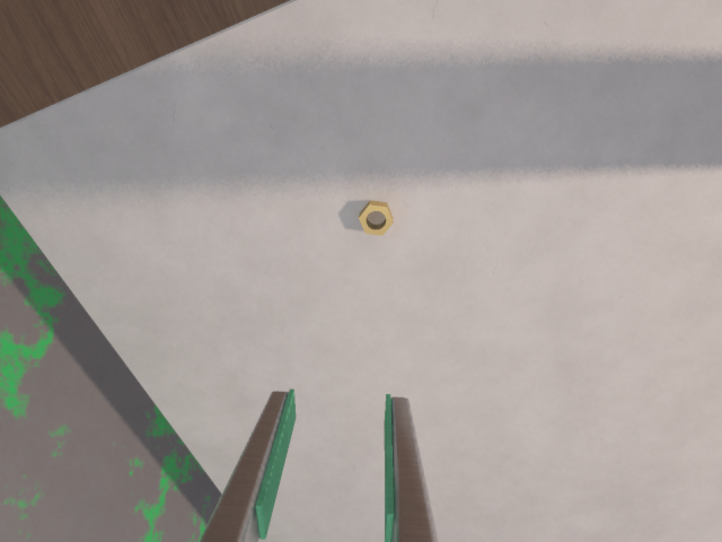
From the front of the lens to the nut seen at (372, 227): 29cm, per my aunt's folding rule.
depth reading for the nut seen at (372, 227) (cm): 29
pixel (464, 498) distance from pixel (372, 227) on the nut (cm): 31.4
